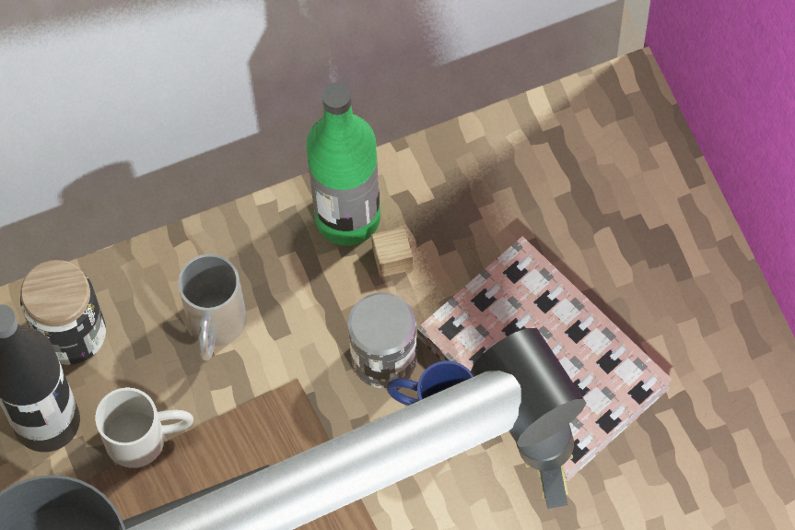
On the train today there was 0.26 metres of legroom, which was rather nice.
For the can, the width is 0.07 metres.
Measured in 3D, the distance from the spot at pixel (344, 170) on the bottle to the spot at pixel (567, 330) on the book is 0.32 metres.
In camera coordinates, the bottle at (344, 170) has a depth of 2.65 metres.
